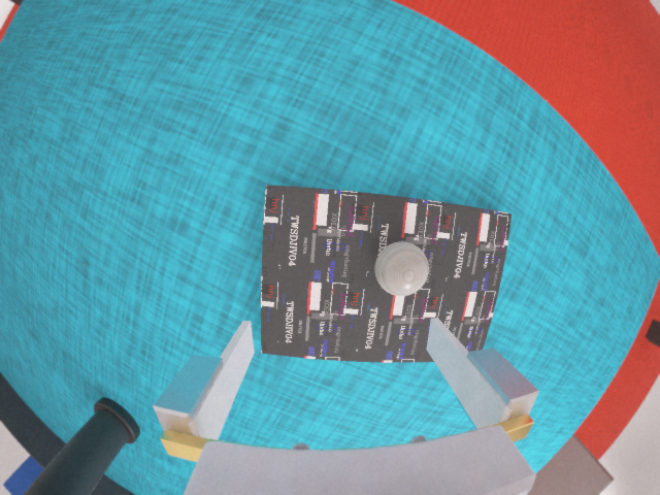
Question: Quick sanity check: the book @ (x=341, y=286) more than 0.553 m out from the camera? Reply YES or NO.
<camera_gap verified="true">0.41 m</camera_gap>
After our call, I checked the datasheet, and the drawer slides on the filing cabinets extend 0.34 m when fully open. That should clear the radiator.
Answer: NO

